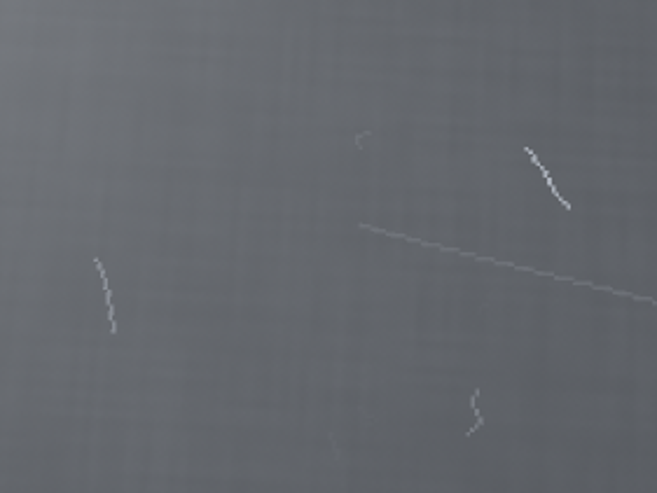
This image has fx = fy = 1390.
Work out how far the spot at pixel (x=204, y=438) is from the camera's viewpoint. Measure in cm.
~22 cm
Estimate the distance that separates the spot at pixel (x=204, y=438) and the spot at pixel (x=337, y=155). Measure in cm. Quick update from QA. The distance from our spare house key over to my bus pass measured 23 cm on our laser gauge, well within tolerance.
~5.2 cm
